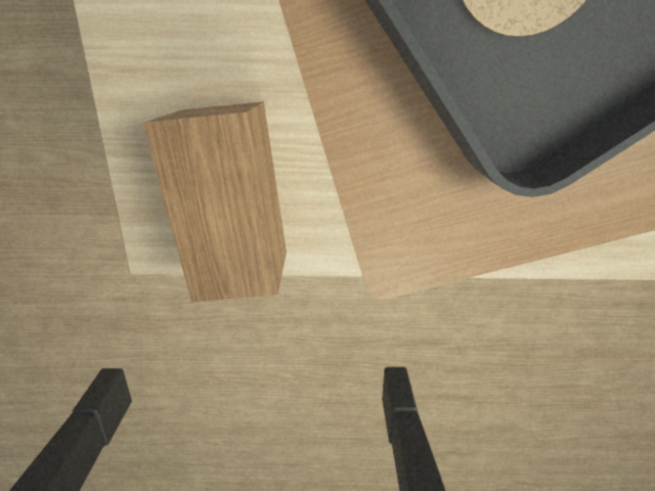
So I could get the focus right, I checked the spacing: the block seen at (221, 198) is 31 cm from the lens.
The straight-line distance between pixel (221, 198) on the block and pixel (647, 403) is 269 cm.
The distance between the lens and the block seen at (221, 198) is 31 cm.
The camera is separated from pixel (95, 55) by 34.6 cm.
